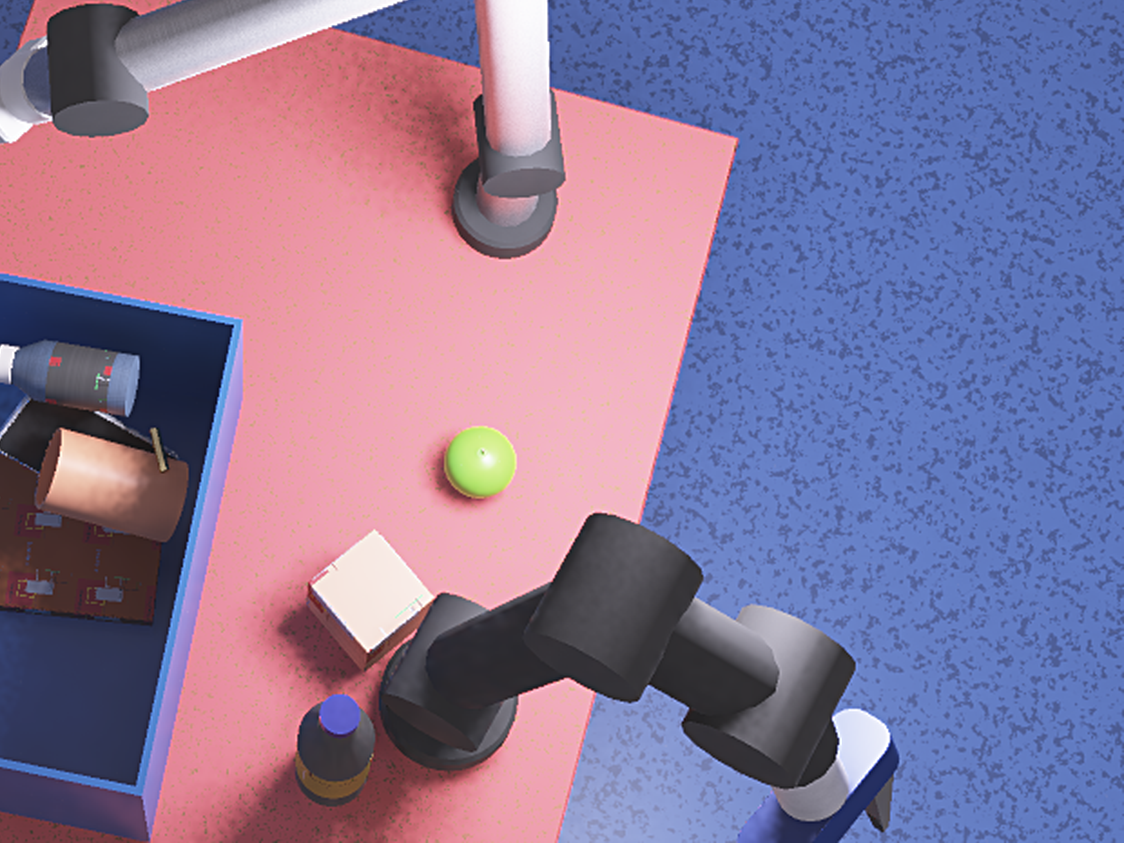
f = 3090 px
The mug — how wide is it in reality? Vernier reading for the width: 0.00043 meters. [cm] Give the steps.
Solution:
0.00043 meters can't be right, so I'll go by the picture.
Distance ~ 246.4 cm
Edge pixels: (102, 524), (122, 447)
Size in pixels = sqrt((122 - 102)**2 + (524 - 447)**2) = 80 px
Physical size = distance * size in pixels / focal length = 246.4 * 80 / 3090 = 6.4 cm
